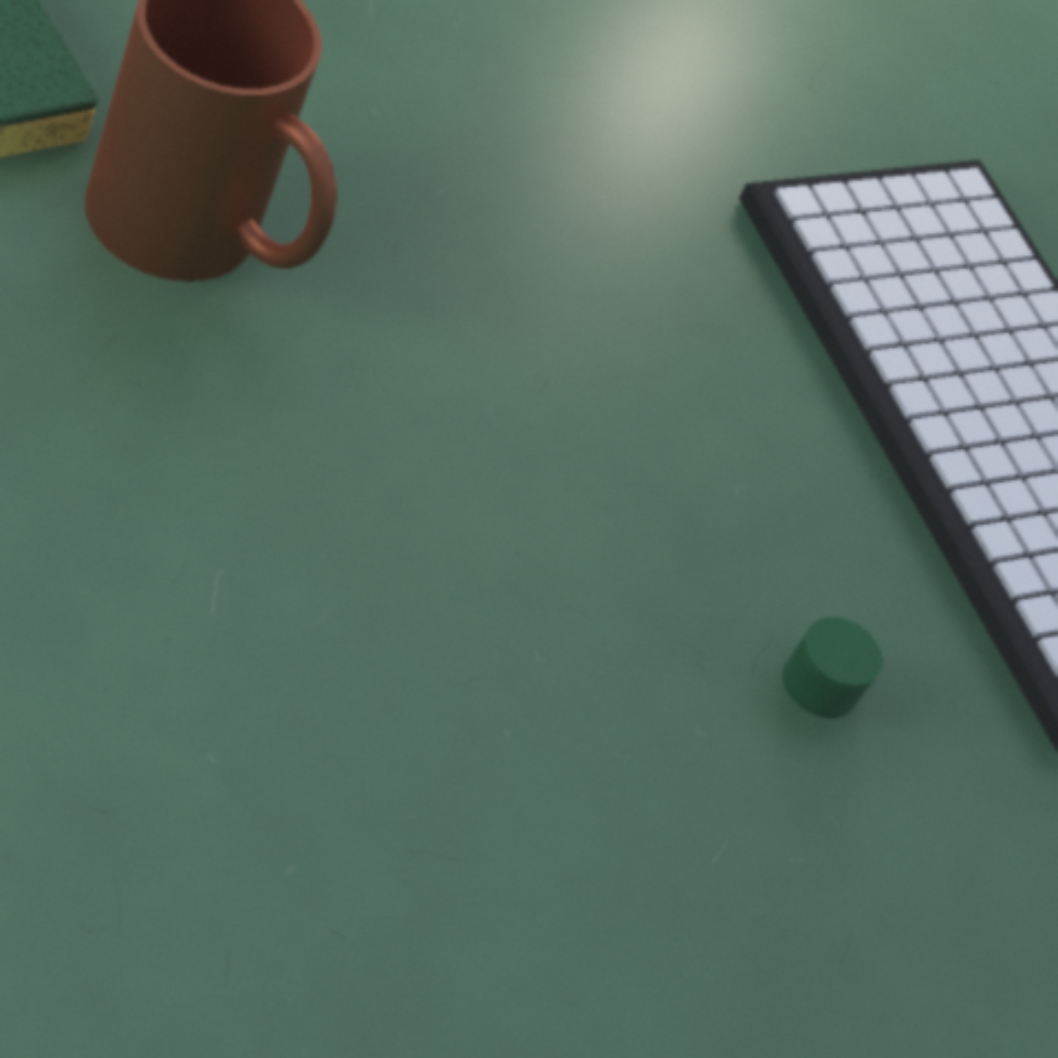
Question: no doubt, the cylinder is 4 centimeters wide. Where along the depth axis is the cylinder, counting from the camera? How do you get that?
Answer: Actual span ≈ 4.0 cm (your figure)
Edges: (798, 644), (865, 690)
Span in pixels = √((865 - 798)² + (690 - 644)²) = 81 px
Focal length ≈ 2770 px
Distance from the camera = focal length × actual span / span in pixels = 2770 × 4.0 / 81 = 136.8 cm
